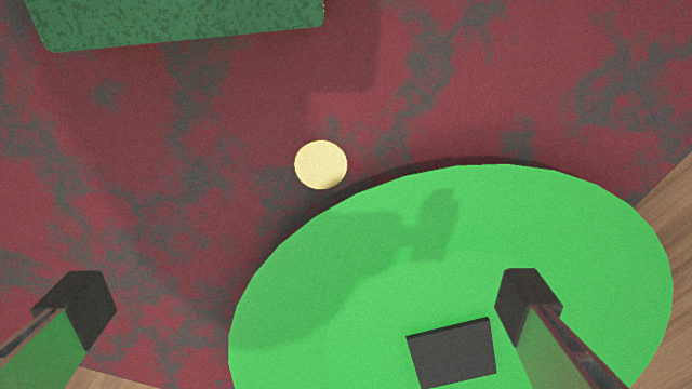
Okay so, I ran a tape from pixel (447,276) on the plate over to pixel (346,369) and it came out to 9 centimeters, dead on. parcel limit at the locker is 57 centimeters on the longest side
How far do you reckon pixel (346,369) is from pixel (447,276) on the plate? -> 9 centimeters
